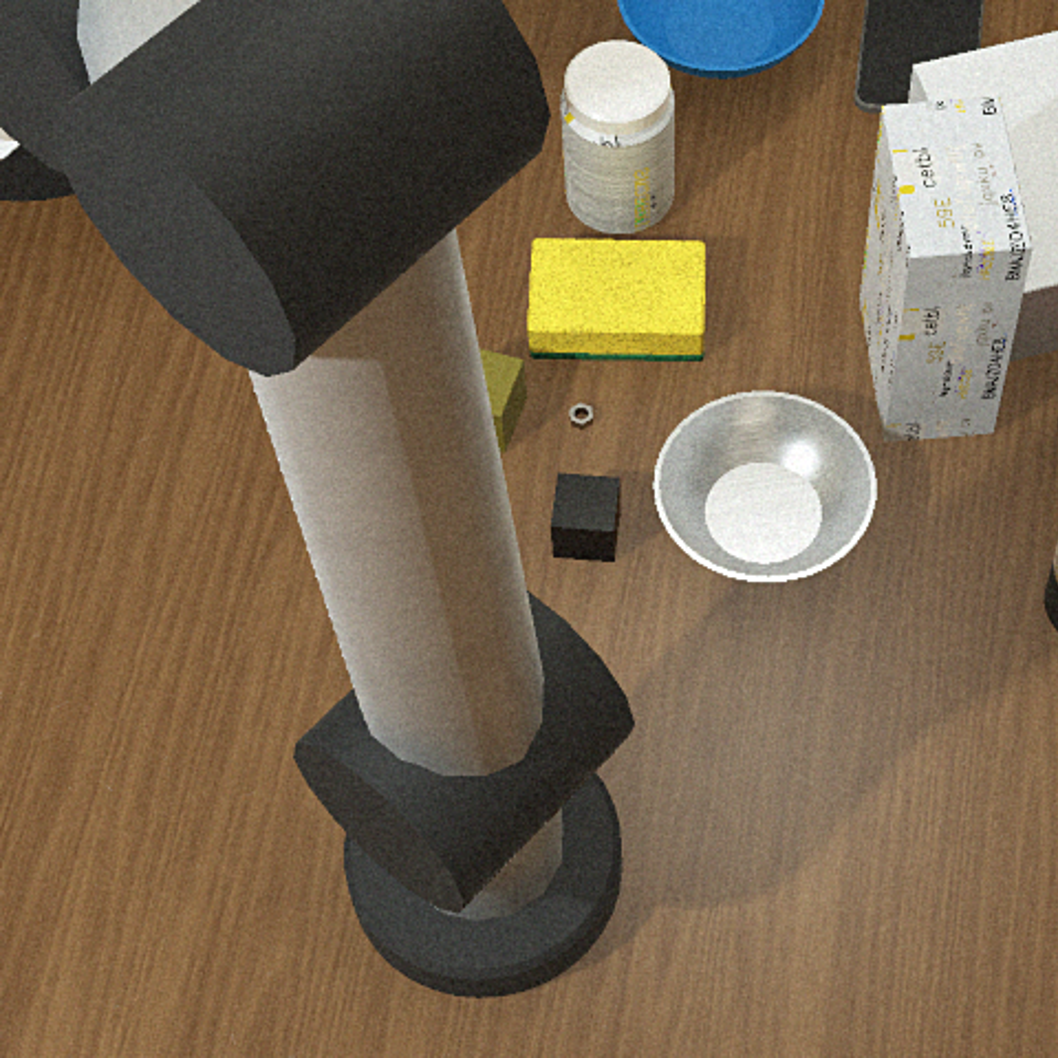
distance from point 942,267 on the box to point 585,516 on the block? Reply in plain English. Measured in 3D, the distance from point 942,267 on the box to point 585,516 on the block is 24 cm.
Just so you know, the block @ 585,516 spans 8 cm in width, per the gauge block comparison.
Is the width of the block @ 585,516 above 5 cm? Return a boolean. true
